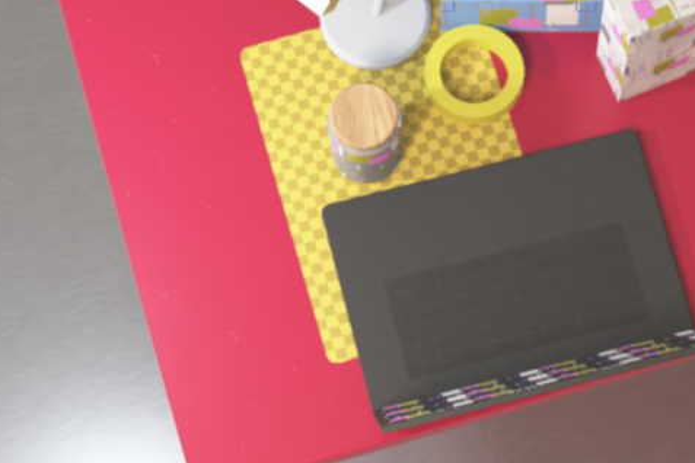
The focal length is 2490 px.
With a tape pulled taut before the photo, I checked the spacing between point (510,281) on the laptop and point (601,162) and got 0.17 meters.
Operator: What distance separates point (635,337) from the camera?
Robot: The camera is 2.69 meters from point (635,337).
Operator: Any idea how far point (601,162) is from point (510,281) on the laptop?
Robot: 0.17 meters
